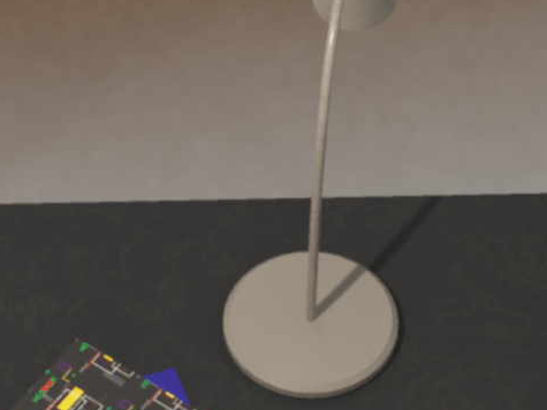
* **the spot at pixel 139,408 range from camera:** 3.72 meters
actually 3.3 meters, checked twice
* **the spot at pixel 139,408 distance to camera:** 3.3 meters
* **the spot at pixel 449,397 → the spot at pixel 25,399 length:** 0.33 meters
